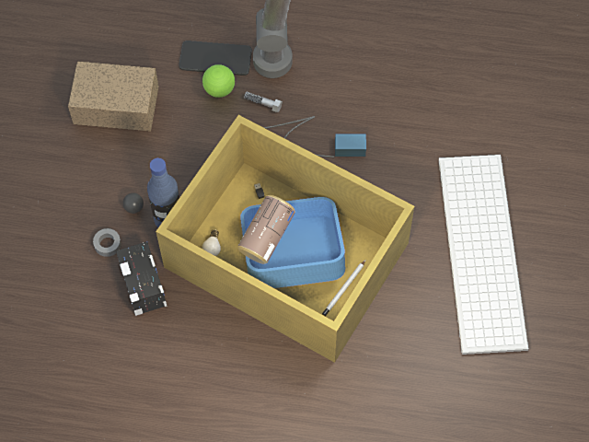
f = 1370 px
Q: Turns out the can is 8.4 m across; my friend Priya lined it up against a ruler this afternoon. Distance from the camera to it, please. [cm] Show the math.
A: 8.4 m can't be right, so I'll go by the picture.
Real span ≈ 6.6 cm
Endpoints: (251, 221), (281, 237)
Apparent span = √((281 - 251)² + (237 - 221)²) = 34 px
Depth = focal length × real span / apparent span = 1370 × 6.6 / 34 = 265.9 cm
